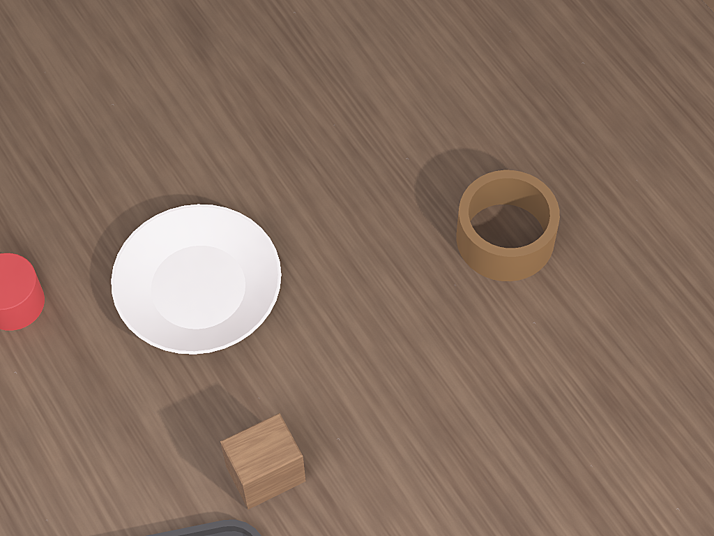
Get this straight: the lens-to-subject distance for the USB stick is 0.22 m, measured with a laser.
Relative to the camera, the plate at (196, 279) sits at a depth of 1.43 m.
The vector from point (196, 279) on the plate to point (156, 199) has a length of 0.1 m.
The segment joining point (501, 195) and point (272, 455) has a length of 0.36 m.
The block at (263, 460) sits 1.28 m from the camera.
